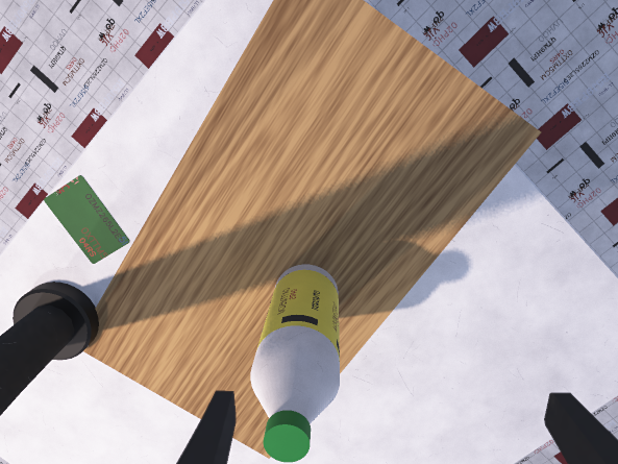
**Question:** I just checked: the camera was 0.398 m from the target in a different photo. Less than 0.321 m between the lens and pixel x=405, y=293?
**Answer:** no

